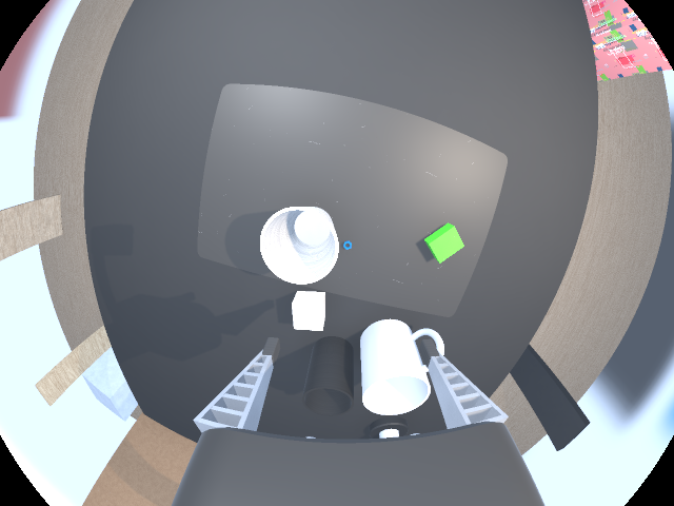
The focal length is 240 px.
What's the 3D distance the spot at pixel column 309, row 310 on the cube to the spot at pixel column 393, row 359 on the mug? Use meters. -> 0.122 m
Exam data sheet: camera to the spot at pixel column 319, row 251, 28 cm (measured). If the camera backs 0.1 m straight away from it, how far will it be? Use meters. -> 0.38 m
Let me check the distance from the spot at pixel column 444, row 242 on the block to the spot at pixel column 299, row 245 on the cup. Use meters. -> 0.181 m
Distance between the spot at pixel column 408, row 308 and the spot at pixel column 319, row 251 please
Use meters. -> 0.157 m
